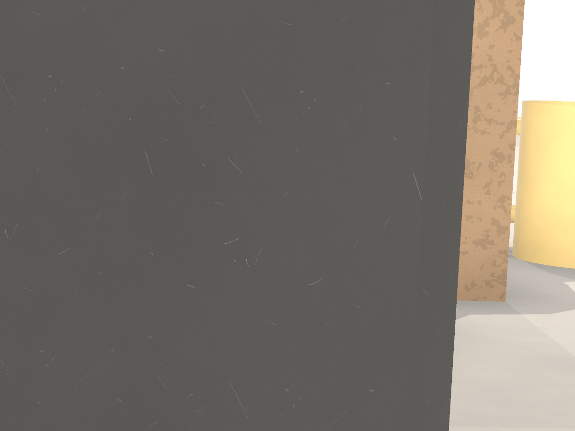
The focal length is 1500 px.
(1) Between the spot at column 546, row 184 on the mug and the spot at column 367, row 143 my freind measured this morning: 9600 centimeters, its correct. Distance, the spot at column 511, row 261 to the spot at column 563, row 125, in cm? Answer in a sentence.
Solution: That's roughly 7.7 centimeters.
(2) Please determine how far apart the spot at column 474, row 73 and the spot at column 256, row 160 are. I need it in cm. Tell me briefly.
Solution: About 39.9 centimeters, straight-line.
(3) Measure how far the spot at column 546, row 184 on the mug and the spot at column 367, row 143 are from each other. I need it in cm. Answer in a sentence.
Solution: I think there's been a mix-up: it looks like 54.5 centimeters, not 9600 centimeters.
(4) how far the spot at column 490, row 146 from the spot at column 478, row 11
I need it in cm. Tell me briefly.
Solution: approx 5.9 centimeters
